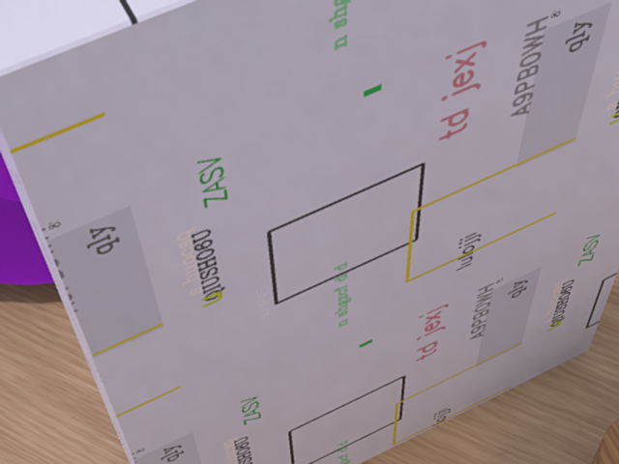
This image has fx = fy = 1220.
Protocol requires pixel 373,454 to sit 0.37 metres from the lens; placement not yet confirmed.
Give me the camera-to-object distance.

0.506 metres

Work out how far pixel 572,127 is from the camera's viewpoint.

0.363 metres

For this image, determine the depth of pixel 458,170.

0.351 metres

